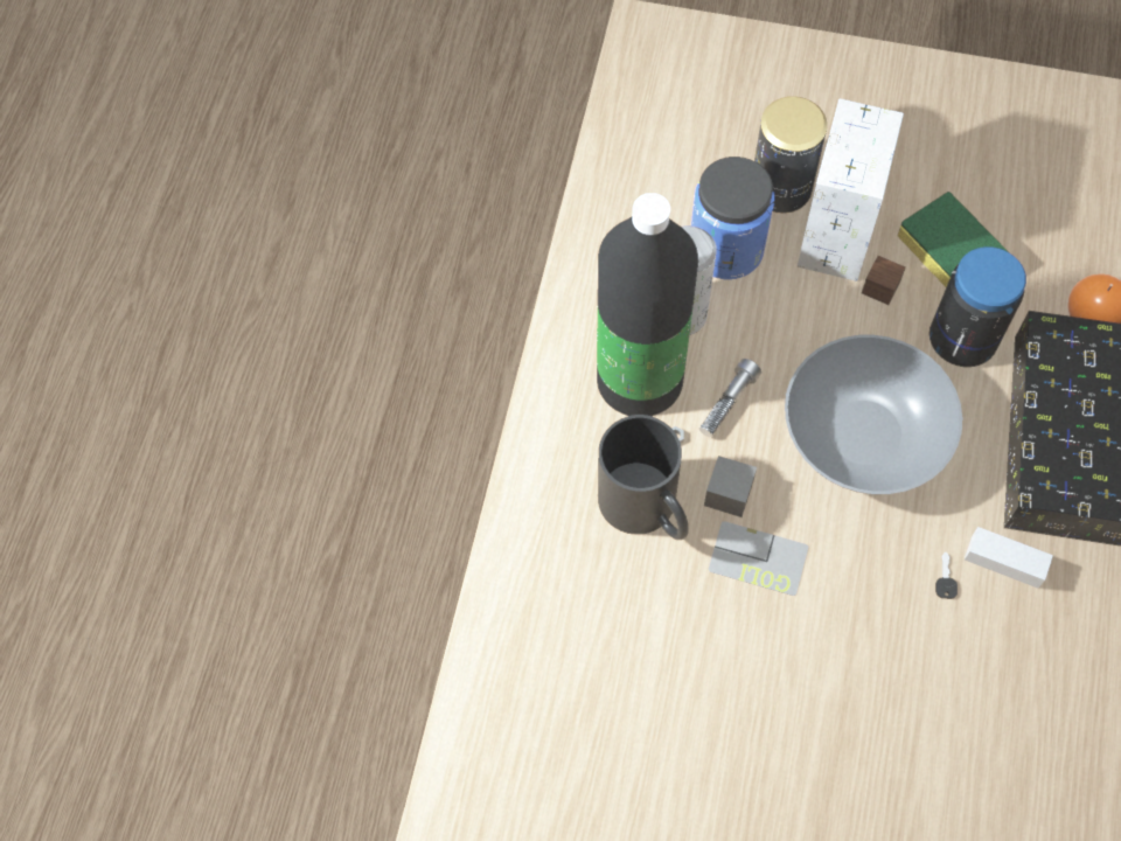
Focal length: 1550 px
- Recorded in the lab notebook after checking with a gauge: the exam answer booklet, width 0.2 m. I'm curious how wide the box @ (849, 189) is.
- 0.06 m
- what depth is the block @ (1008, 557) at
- 1.45 m
